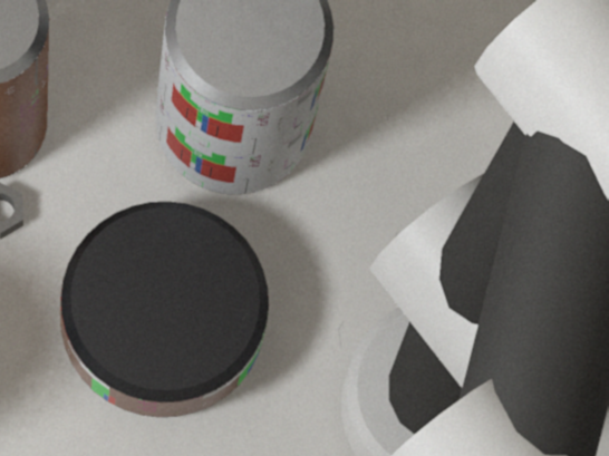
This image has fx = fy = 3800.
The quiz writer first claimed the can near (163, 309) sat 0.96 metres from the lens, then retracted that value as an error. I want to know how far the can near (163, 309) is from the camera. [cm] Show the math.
Real size: about 8.4 cm
Opposite edges: (60, 309), (268, 309)
Size in pixels = 268 - 60 = 208 px
Depth = focal length * real size / size in pixels = 3800 * 8.4 / 208 = 153.5 cm
